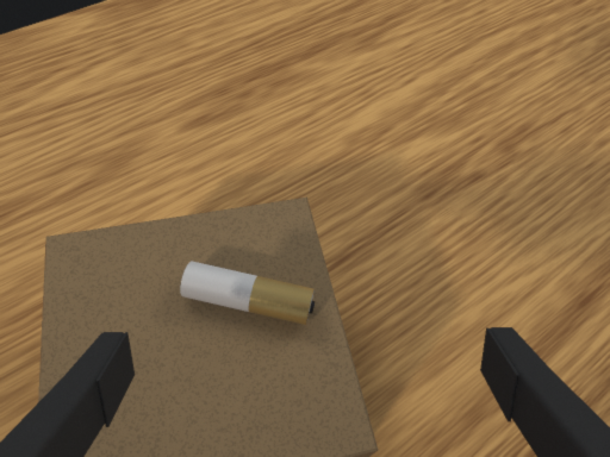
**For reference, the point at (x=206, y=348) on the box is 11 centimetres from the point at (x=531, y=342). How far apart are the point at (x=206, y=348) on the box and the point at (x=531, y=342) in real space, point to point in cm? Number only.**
11

